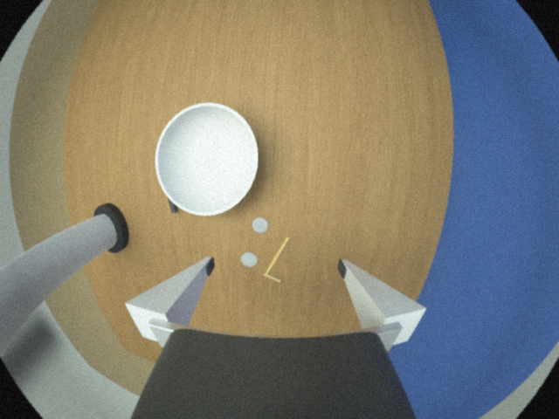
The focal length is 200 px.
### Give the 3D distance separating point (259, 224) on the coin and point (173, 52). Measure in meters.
0.29m

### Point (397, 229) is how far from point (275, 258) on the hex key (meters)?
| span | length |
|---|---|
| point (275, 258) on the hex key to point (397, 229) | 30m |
30m can't be right. It looks like about 0.183m.

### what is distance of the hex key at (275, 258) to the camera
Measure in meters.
0.262m

